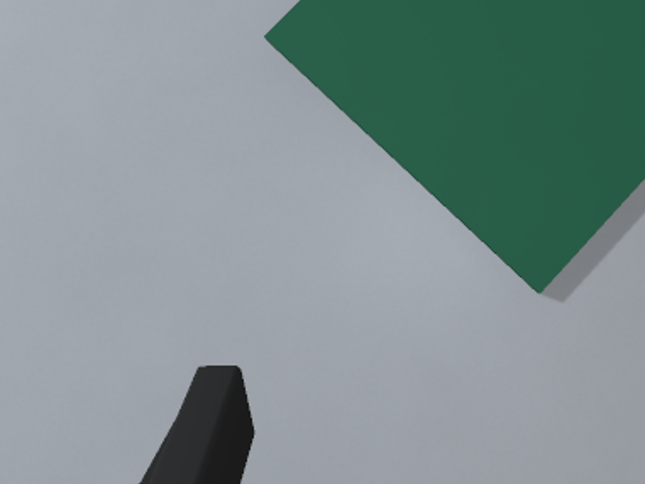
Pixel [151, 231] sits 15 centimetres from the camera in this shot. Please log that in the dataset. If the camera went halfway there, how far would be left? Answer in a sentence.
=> It works out to 7.5 centimetres.
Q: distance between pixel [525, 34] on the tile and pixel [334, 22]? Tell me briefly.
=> Straight line: 4.2 centimetres.
